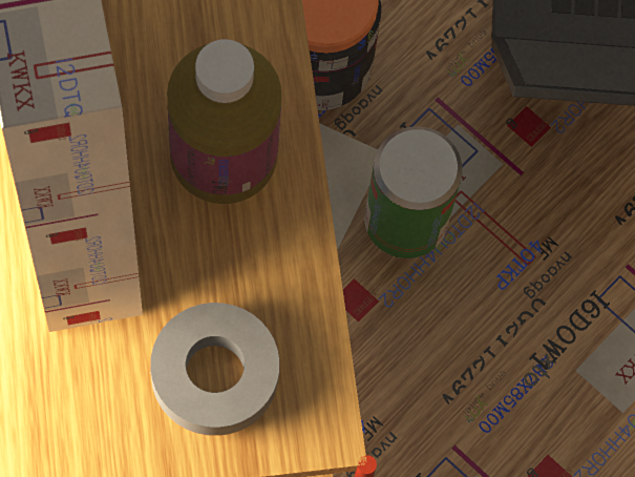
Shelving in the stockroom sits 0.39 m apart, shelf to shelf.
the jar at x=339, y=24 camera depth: 1.76 m
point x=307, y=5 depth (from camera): 1.77 m
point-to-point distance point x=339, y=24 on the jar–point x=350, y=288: 0.21 m
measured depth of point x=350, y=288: 1.83 m
